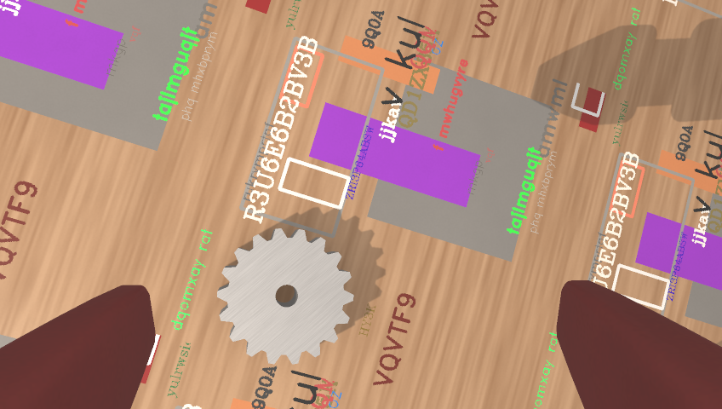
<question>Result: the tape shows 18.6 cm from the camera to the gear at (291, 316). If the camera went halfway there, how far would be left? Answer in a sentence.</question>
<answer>Going by the figure you gave, it's 9.3 cm.</answer>
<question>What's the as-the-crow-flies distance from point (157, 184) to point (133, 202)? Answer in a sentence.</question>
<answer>The 3D distance between point (157, 184) and point (133, 202) comes to 0.9 cm.</answer>
